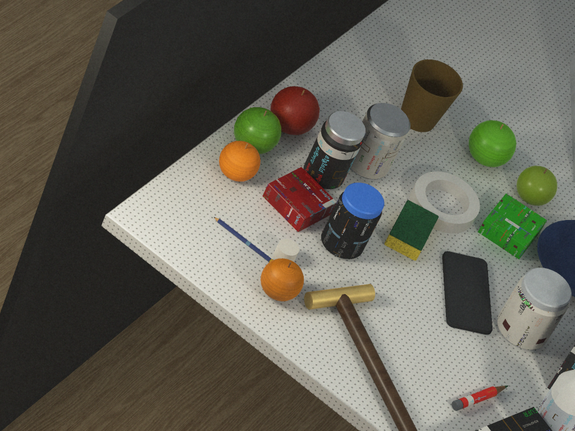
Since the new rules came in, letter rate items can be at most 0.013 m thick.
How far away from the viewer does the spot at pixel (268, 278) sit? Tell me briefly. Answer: Estimated at 3.35 m.
